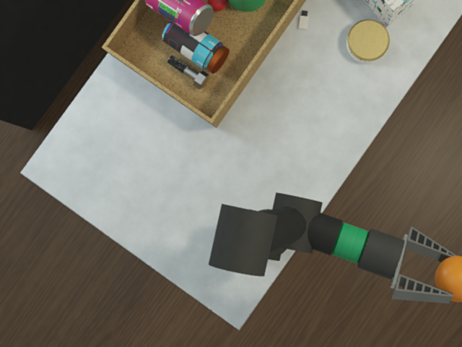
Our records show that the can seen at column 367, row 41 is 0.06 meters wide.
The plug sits 1.1 meters from the camera.
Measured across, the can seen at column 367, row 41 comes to 0.06 meters.
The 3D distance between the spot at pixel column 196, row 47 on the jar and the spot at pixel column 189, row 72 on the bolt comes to 0.04 meters.
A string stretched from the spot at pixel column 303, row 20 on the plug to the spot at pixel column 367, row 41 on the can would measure 0.1 meters.
